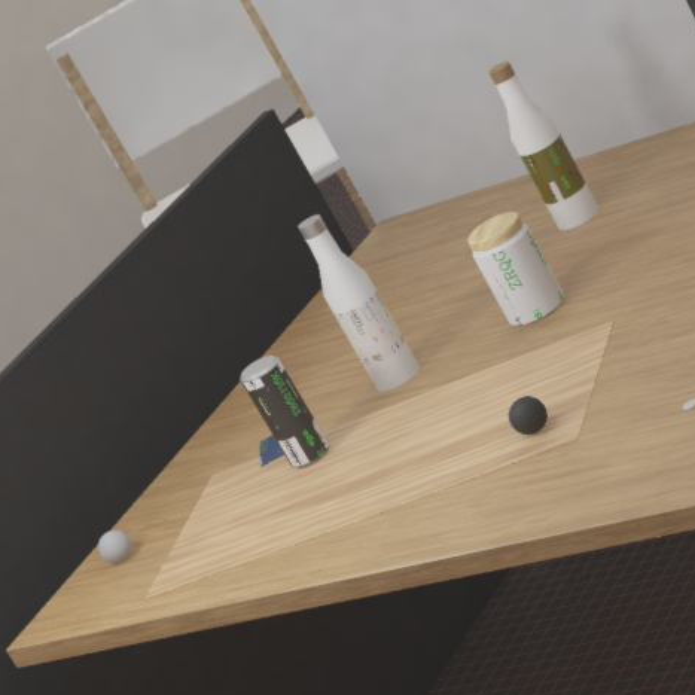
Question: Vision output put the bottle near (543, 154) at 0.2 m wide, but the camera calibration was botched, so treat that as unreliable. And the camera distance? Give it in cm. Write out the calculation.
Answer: Actual size ≈ 5.6 cm
Edges: (520, 154), (558, 134)
Size in the image = √((558 - 520)² + (154 - 134)²) = 43 px
Focal length ≈ 2550 px
Distance = focal length × actual size / size in the image = 2550 × 5.6 / 43 = 332.1 cm
